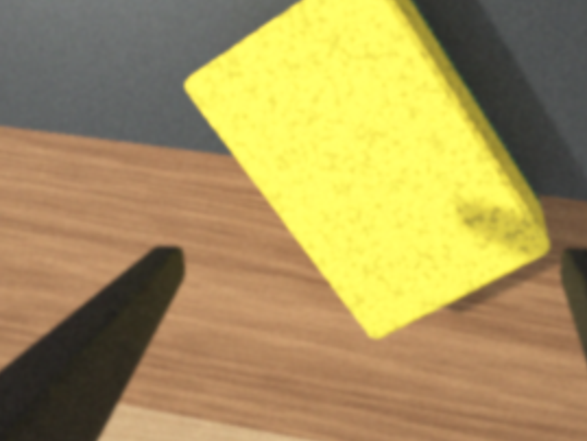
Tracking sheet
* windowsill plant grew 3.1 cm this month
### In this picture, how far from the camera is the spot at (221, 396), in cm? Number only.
32.5

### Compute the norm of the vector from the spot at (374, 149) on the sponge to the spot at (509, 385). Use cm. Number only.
13.3

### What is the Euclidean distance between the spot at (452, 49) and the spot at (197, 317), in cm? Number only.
15.8

